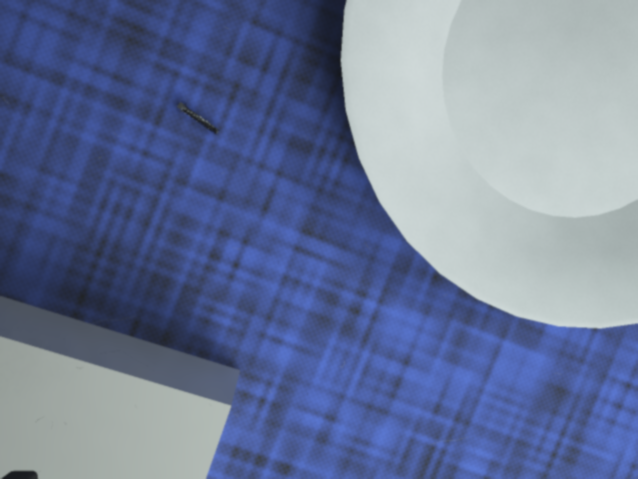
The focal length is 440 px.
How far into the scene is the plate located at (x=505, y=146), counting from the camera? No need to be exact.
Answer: 20 centimetres
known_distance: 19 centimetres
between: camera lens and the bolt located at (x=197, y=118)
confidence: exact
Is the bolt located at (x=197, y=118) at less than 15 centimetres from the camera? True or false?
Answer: false
